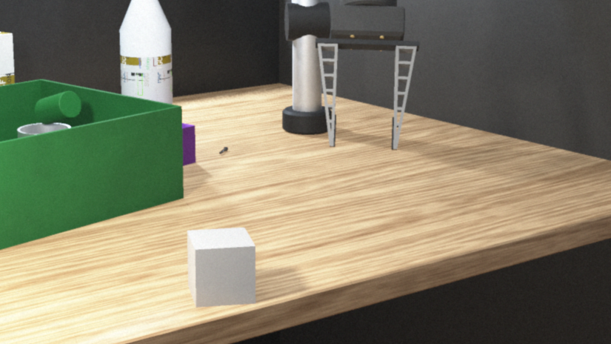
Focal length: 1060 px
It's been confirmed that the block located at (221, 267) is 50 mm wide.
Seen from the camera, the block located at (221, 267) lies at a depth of 795 mm.
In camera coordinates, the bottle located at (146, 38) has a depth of 1229 mm.
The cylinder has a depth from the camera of 1096 mm.
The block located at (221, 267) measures 50 mm across.
